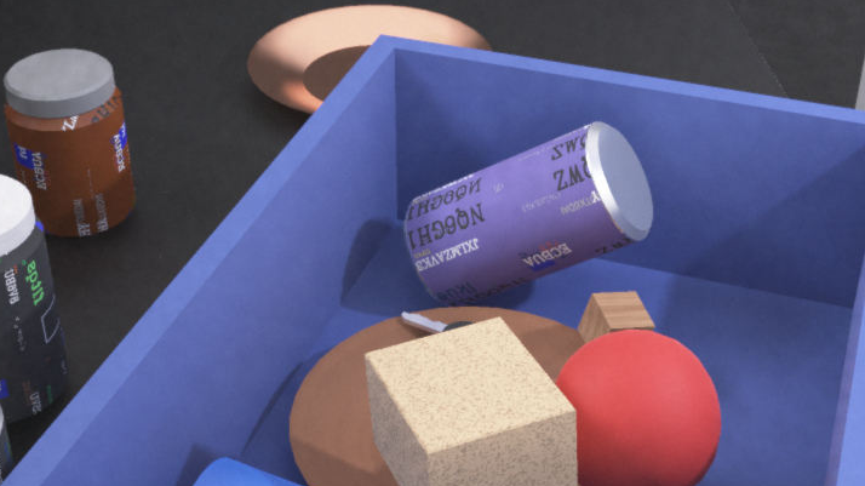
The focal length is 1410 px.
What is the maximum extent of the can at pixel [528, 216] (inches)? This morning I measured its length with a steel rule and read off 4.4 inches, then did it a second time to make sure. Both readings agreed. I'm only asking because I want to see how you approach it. 4.4 inches
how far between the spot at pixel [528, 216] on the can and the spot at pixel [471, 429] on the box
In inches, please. 6.5 inches
